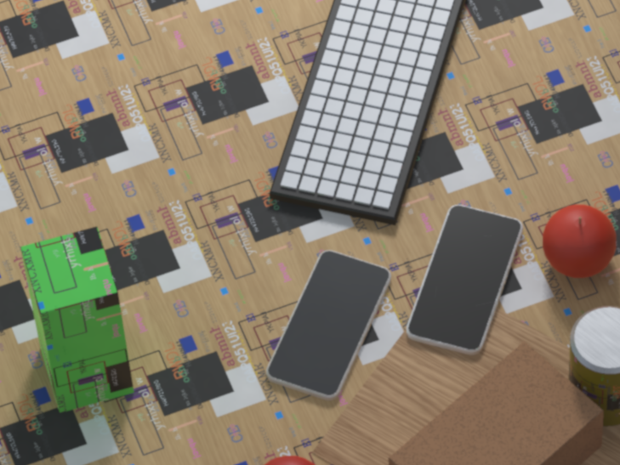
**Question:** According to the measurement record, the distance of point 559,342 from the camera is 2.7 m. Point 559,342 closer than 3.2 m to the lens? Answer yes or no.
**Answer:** Yes.

